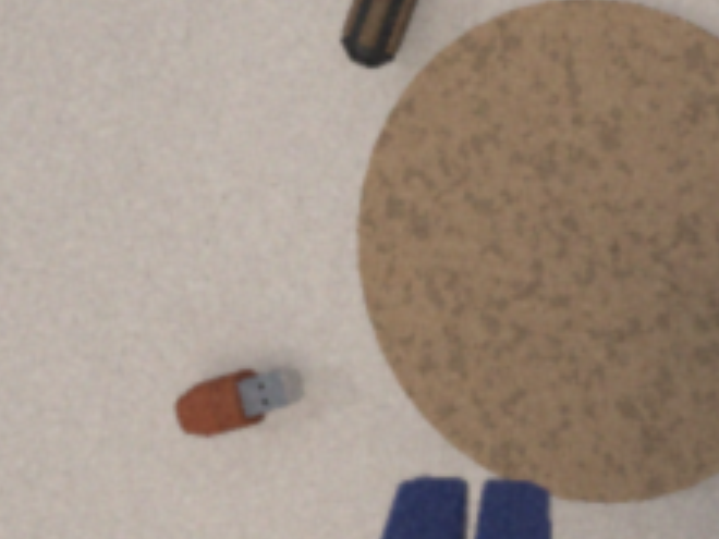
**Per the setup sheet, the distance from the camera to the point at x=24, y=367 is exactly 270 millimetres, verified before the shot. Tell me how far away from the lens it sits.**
270 millimetres

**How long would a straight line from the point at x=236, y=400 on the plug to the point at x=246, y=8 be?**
74 millimetres

